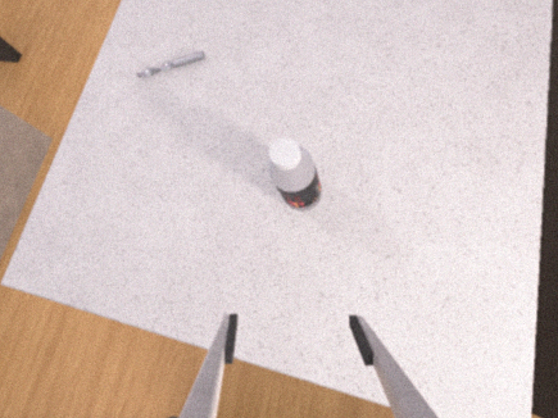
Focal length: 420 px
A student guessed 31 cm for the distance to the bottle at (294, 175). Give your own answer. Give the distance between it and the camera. Around 42.8 cm.
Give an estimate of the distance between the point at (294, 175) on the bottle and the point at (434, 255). About 18.6 cm apart.
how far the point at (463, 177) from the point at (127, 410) I'd say 125.8 cm.
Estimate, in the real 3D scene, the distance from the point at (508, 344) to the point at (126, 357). Roughly 122.5 cm in a straight line.
